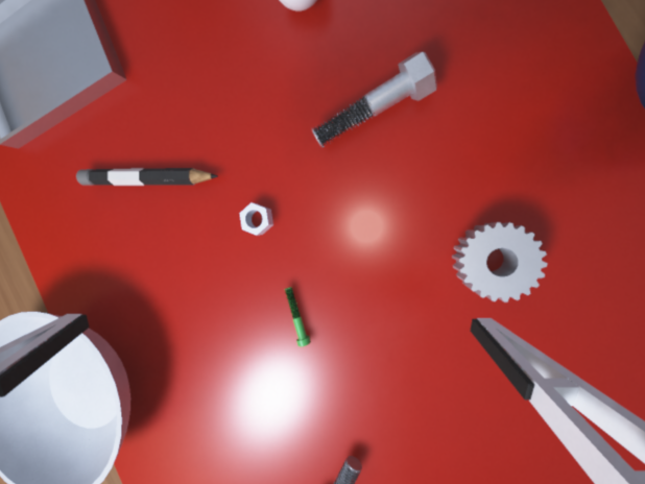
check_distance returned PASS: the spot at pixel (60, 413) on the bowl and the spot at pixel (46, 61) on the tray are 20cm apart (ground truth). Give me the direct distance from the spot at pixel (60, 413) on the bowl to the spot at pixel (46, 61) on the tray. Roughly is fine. 20cm
